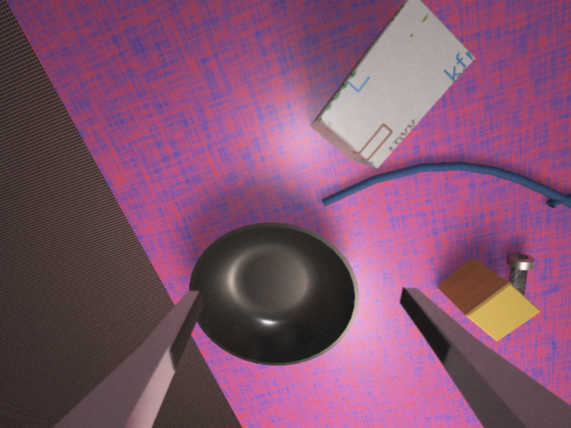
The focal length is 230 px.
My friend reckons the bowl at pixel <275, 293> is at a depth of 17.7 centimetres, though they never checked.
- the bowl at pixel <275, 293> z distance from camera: 20.3 centimetres
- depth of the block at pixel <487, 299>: 16.1 centimetres
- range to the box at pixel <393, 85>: 10.5 centimetres
